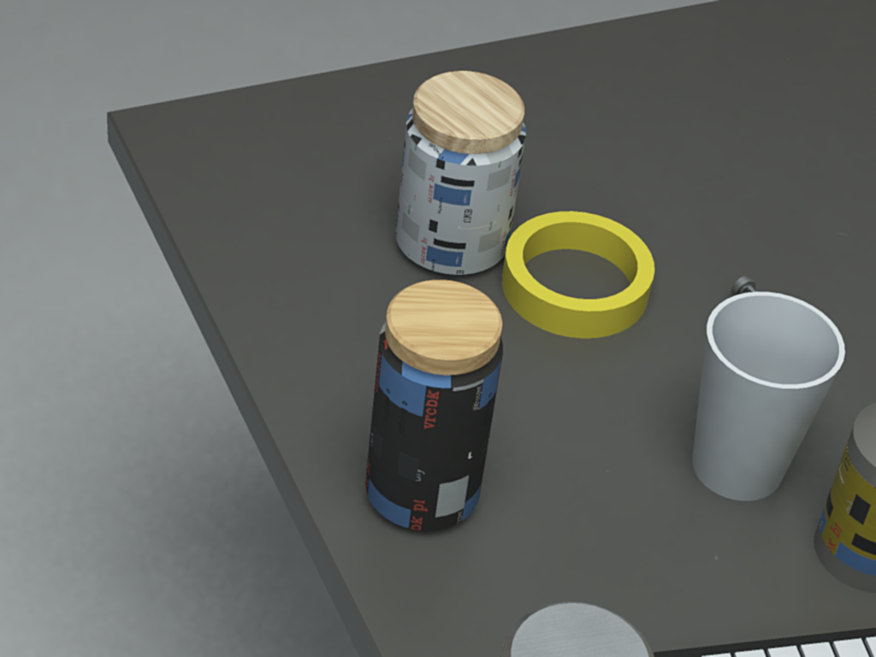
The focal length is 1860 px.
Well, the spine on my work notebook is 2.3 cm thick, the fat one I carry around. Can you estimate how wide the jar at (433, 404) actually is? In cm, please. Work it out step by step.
Distance ≈ 101.3 cm
Opposite edges: (374, 399), (493, 411)
Apparent span = √((493 − 374)² + (411 − 399)²) = 120 px
Real span = distance × apparent span / focal length = 101.3 × 120 / 1860 = 6.5 cm
